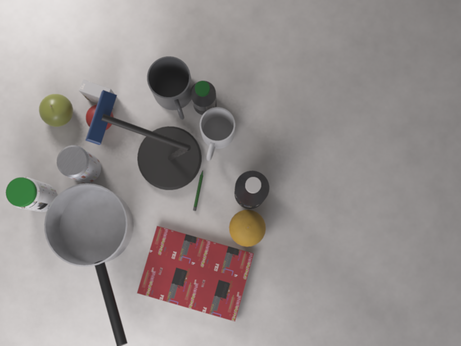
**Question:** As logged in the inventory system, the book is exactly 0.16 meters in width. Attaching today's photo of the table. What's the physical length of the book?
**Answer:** 0.24 meters

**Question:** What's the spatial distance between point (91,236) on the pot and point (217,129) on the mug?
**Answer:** 0.39 meters

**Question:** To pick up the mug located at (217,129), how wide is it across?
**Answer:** 0.08 meters

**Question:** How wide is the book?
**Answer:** 0.16 meters

